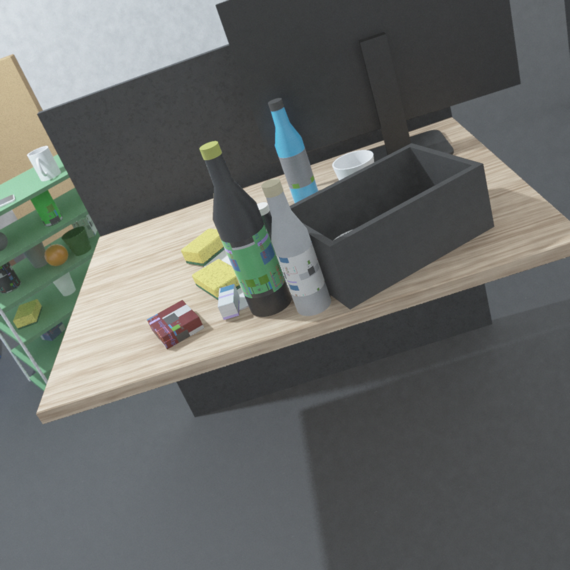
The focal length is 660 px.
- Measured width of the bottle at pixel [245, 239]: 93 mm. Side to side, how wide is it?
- 93 mm
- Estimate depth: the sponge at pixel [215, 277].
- roughly 1568 mm
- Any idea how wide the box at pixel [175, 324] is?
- roughly 96 mm
